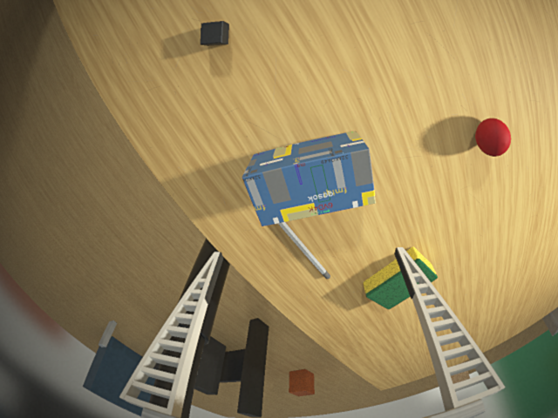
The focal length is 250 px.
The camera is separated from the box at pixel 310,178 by 19.7 cm.
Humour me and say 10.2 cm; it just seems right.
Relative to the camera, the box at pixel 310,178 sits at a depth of 19.7 cm.
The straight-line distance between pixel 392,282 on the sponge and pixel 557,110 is 35.2 cm.
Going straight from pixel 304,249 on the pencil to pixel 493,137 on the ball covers 25.3 cm.
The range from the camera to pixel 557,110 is 15.8 cm.
